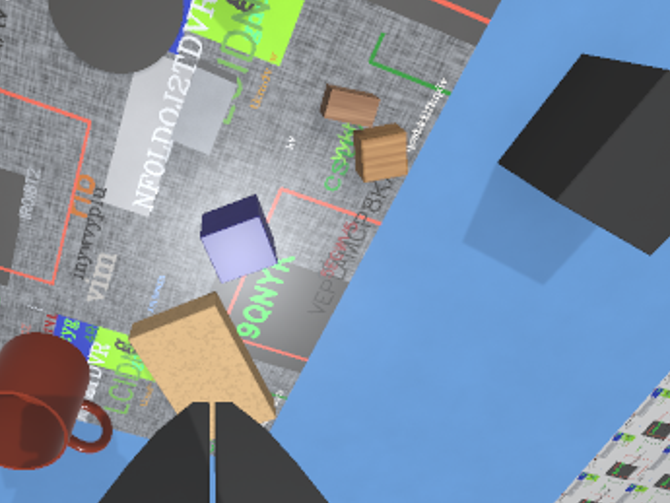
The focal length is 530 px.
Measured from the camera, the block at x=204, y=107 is 13.8 in away.
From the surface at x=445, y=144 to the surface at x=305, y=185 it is 4.3 in.
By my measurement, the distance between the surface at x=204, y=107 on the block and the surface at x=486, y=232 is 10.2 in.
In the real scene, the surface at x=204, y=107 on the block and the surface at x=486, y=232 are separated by 10.2 in, point to point.
